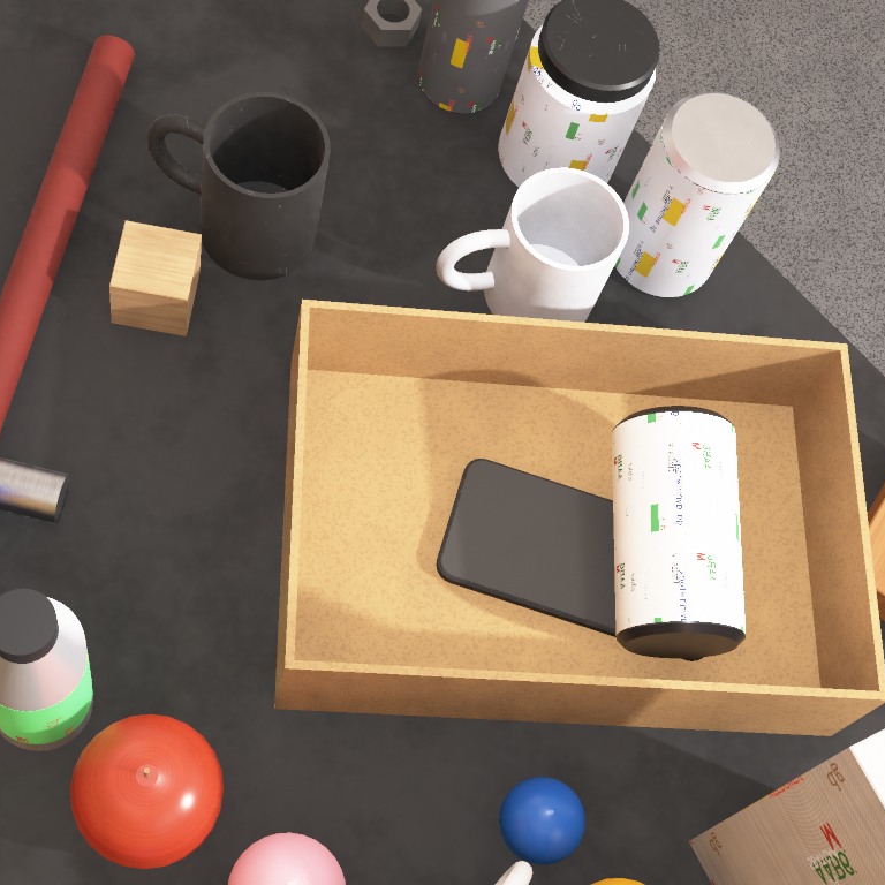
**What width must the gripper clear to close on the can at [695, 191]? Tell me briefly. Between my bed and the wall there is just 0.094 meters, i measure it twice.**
Edge to edge, the can at [695, 191] spans 0.063 meters.

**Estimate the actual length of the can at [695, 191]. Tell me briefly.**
The span of the can at [695, 191] along its longest direction is 0.13 meters.

